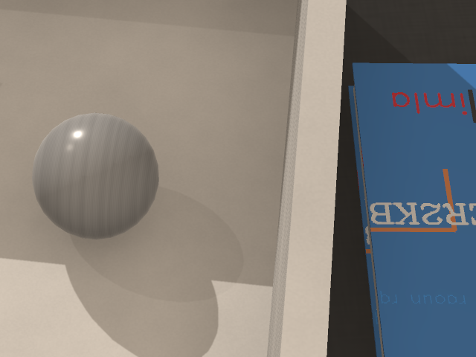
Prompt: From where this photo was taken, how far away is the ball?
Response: 40.9 centimeters

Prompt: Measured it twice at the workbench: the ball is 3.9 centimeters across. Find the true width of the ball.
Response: 3.9 centimeters

